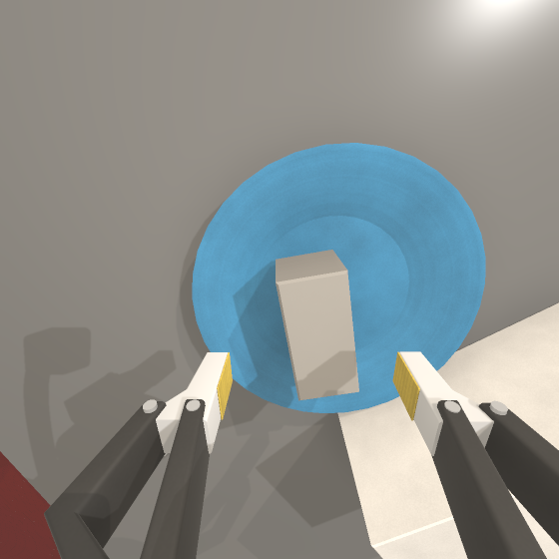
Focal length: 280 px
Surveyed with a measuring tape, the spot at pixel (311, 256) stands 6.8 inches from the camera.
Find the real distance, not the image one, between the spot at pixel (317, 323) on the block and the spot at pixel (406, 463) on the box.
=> 4.2 inches
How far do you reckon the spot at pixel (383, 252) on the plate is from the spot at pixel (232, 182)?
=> 4.1 inches
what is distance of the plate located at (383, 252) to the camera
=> 7.2 inches
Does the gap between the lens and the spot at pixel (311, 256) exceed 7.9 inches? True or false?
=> False
